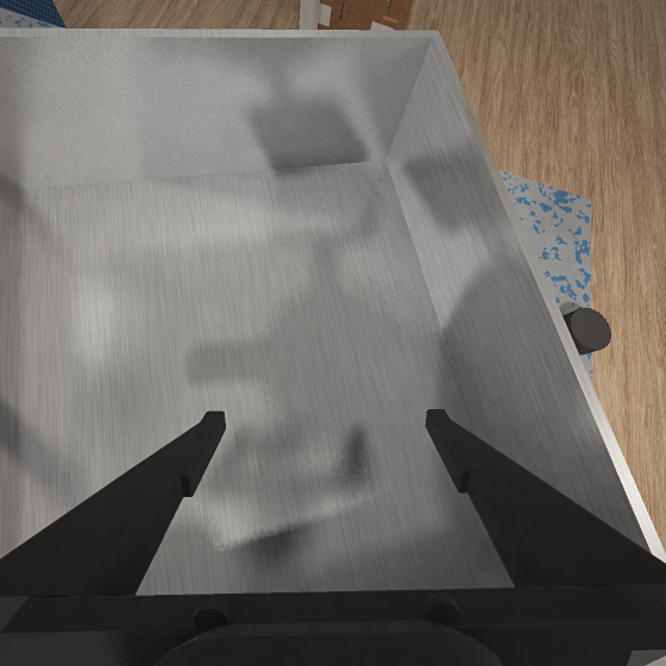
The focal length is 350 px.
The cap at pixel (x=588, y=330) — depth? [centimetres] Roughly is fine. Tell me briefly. 21 centimeters, roughly.
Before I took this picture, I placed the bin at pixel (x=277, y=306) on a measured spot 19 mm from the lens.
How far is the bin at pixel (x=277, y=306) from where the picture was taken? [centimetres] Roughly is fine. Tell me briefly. 19 mm can't be right. It looks like about 19 centimeters.
